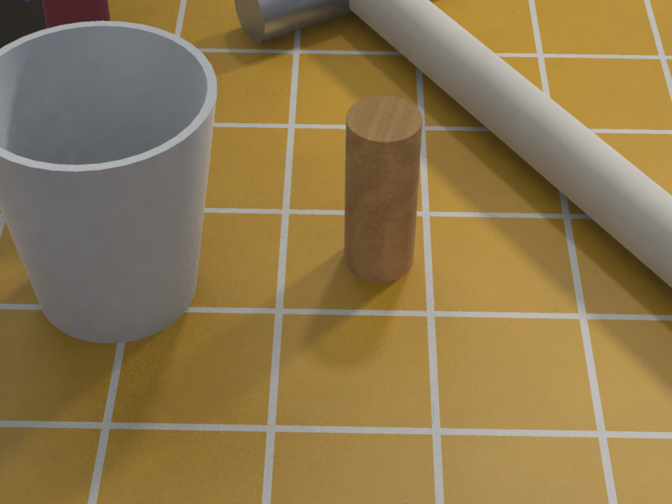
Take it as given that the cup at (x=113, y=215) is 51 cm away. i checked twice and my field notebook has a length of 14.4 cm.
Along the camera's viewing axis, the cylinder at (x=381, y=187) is 56.2 cm out.
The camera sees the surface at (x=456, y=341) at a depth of 57.3 cm.
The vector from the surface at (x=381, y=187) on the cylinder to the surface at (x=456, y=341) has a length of 7.3 cm.
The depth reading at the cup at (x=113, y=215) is 51 cm.
